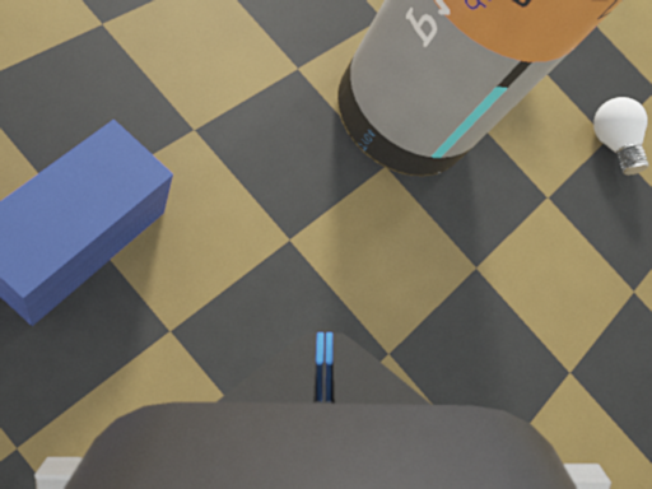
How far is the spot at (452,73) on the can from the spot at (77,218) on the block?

approximately 13.3 centimetres

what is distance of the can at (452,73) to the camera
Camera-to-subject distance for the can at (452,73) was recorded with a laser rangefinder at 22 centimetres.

22 centimetres

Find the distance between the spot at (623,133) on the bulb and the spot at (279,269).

approximately 18.5 centimetres

